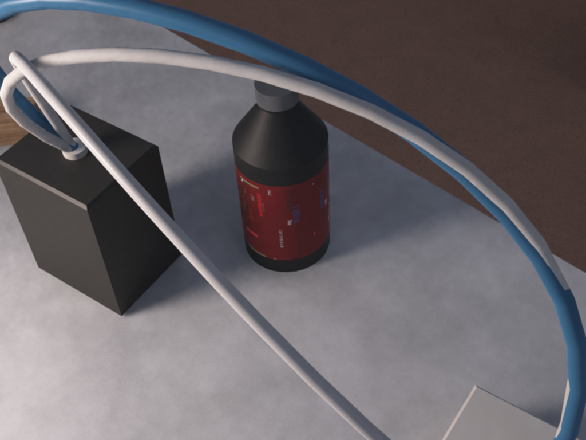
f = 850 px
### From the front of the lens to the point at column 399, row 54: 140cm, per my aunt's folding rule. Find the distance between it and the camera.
In camera coordinates, the point at column 399, row 54 has a depth of 140cm.

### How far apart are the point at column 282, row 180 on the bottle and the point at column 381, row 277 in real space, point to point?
The straight-line distance between the point at column 282, row 180 on the bottle and the point at column 381, row 277 is 9.5cm.

